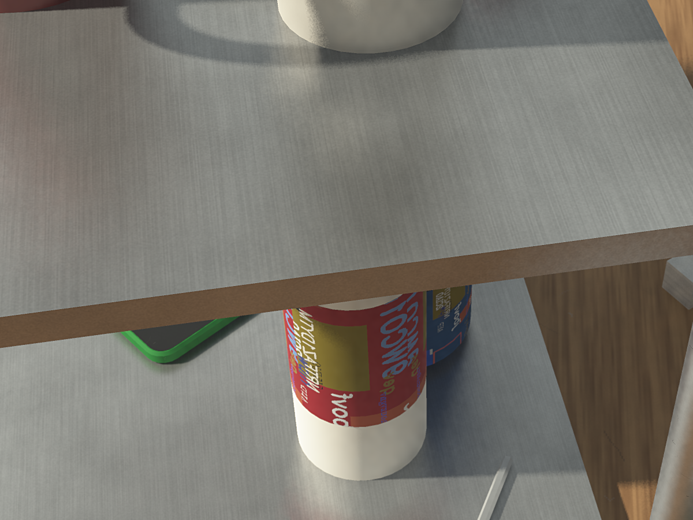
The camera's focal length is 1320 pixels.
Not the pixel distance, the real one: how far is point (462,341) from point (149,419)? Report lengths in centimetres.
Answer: 15.6
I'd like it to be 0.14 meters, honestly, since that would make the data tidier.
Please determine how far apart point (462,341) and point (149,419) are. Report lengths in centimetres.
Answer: 15.6
